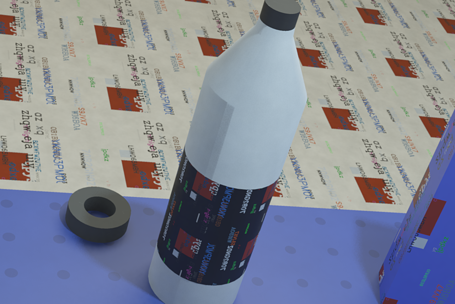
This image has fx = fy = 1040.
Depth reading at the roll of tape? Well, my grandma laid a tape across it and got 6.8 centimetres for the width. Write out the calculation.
Physical span = 6.8 cm (from the question)
Edge pixels: (67, 207), (128, 222)
Span in the image = √((128 - 67)² + (222 - 207)²) = 63 px
Distance = focal length · physical span / span in the image = 1040 · 6.8 / 63 = 112.3 cm
